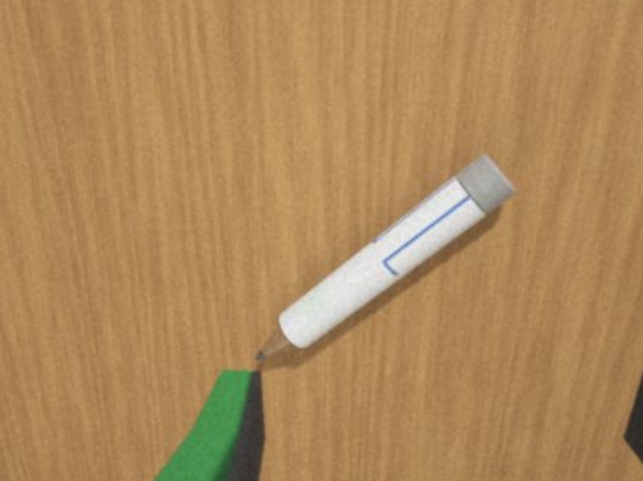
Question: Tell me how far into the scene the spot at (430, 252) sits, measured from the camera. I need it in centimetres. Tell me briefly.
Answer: About 16.8 centimetres from the camera.

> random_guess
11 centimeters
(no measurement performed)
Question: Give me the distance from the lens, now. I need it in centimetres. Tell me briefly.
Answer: Somewhere near 16.8 centimetres.

